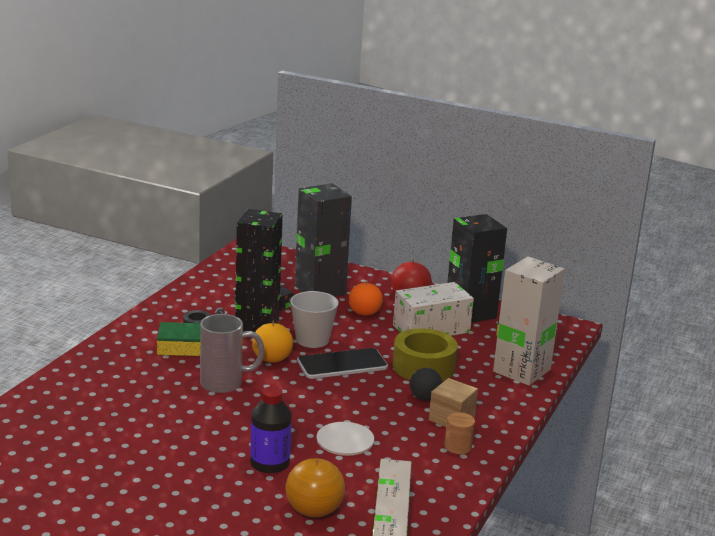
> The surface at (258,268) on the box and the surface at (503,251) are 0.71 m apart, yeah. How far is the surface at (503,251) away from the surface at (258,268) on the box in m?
0.71 meters.
